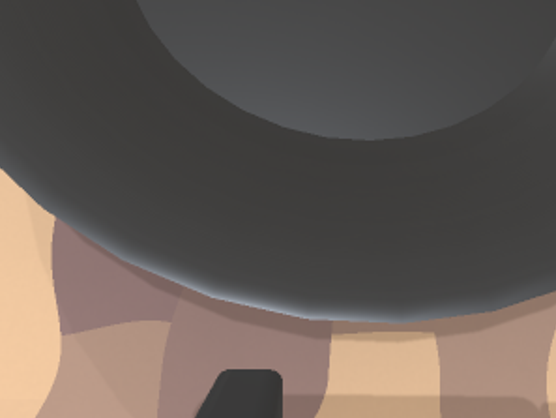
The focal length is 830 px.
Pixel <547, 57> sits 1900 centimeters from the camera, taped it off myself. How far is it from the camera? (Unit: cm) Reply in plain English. Roughly 13.7 centimeters. The 1900 centimeters figure must have the wrong number or unit.
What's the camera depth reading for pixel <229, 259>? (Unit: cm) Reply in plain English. Estimated at 11.1 centimeters.
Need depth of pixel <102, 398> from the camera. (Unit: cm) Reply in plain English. Looks like 12.3 centimeters.
